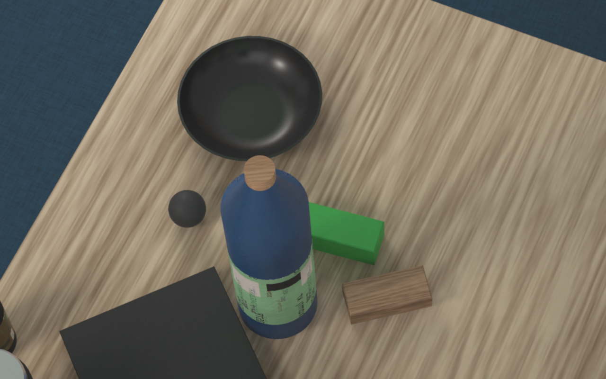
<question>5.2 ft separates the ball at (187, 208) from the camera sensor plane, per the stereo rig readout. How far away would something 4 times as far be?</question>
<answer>20.8 ft</answer>
